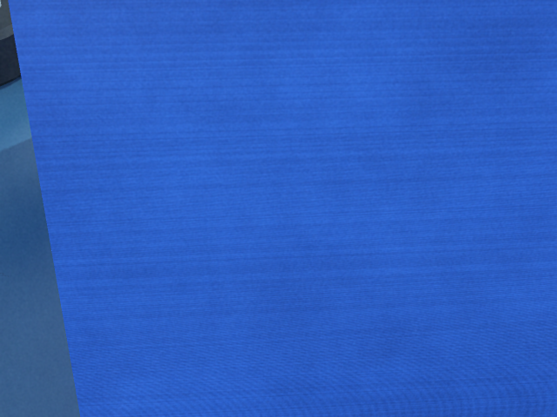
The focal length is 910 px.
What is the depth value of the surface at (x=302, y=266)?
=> around 24.3 centimeters
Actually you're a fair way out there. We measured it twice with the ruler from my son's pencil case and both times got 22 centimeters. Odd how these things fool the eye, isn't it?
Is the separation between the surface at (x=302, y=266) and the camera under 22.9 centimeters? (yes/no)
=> yes
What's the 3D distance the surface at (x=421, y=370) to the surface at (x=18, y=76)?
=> around 33.5 centimeters
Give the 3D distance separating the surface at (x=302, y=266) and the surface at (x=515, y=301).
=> around 5.7 centimeters
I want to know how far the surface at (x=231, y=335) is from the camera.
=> around 23.2 centimeters
